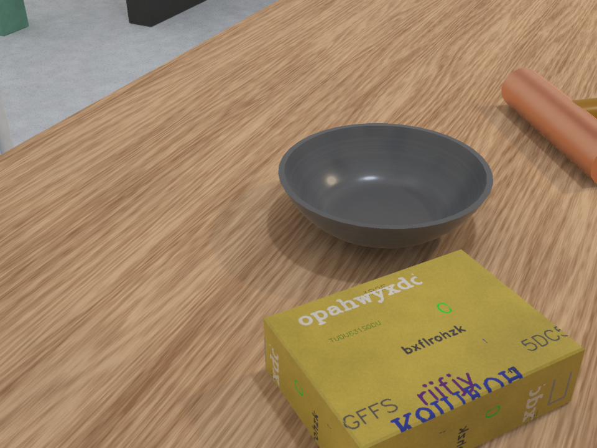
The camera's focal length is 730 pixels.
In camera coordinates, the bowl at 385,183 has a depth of 40 centimetres.
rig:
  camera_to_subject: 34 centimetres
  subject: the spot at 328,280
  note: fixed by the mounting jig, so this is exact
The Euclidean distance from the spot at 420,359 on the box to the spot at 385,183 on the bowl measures 16 centimetres.
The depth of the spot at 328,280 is 34 centimetres.
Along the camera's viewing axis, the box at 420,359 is 26 centimetres out.
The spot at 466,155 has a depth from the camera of 38 centimetres.
